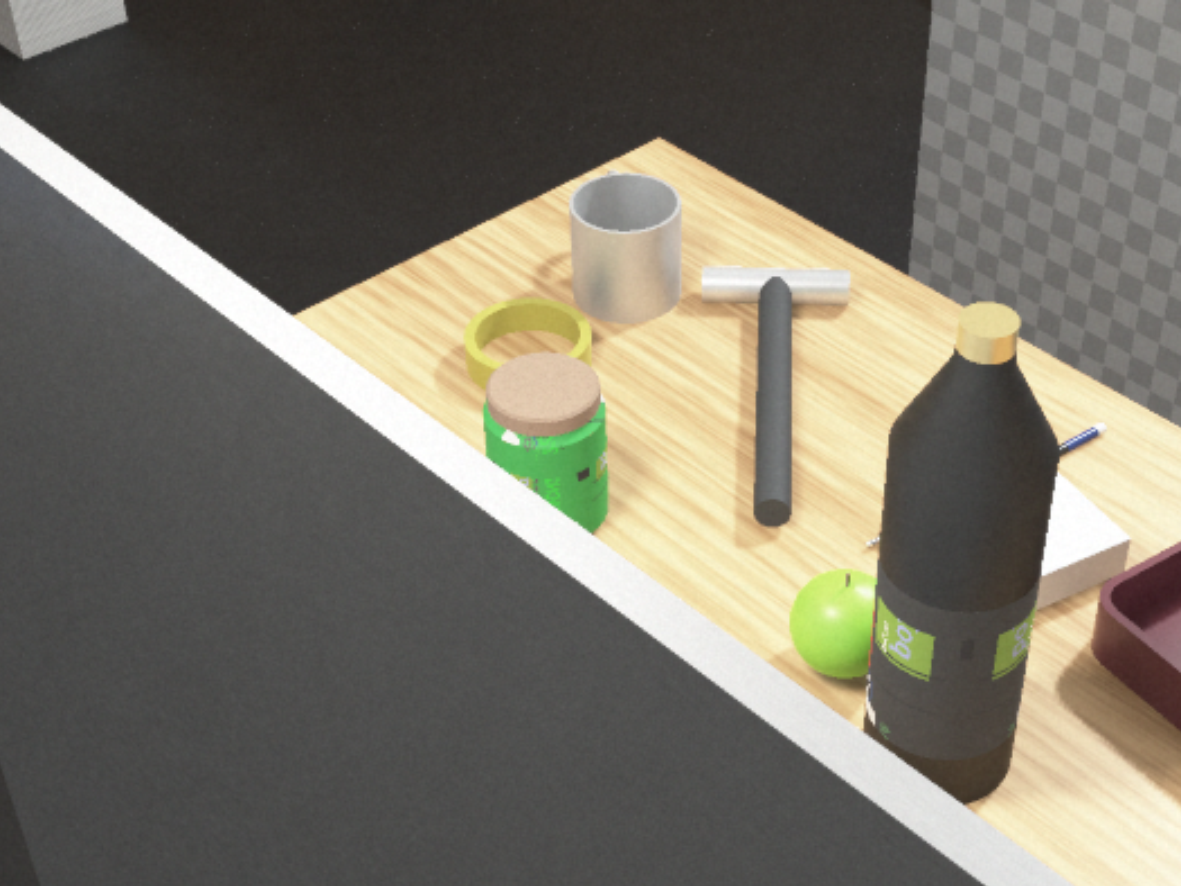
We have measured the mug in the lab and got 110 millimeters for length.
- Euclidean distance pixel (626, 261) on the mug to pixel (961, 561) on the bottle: 502 millimeters.
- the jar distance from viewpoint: 1220 millimeters.
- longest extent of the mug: 110 millimeters.
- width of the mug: 76 millimeters.
